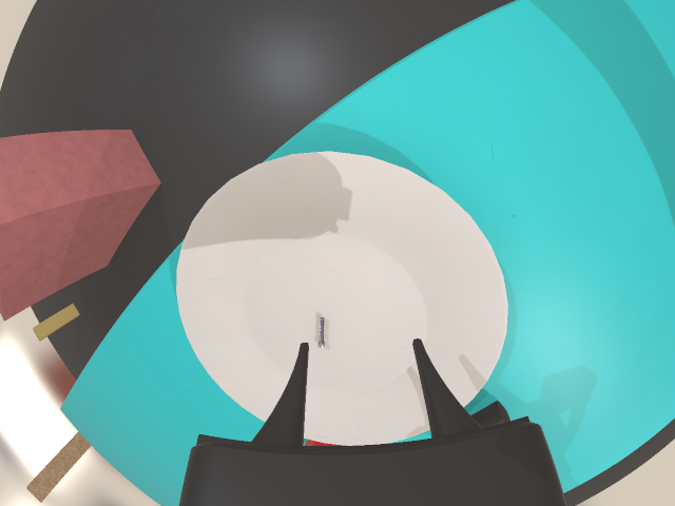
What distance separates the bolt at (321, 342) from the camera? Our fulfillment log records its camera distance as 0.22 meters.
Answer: I'll go with the given 0.22 meters.
